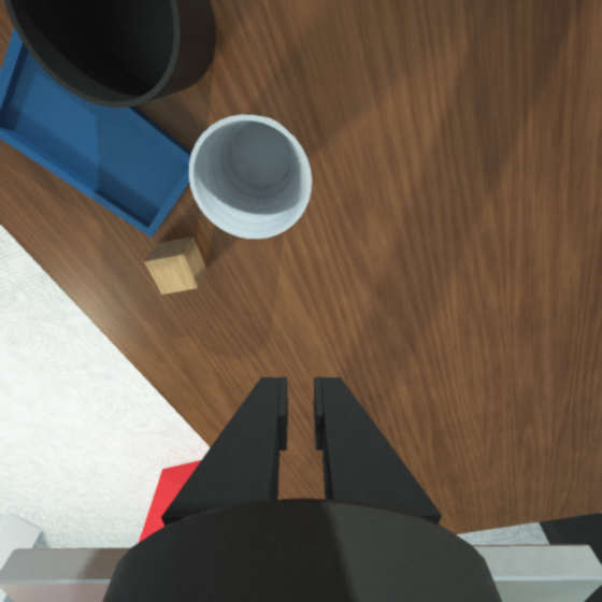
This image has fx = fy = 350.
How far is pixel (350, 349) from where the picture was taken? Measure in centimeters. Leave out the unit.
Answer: 44.6
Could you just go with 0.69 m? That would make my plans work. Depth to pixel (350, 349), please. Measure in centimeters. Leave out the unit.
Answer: 44.6
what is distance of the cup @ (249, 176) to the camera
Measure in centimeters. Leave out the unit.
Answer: 31.4
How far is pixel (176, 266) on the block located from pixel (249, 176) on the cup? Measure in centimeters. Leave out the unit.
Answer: 10.7
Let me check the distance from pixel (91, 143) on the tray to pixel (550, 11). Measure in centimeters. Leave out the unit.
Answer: 37.1
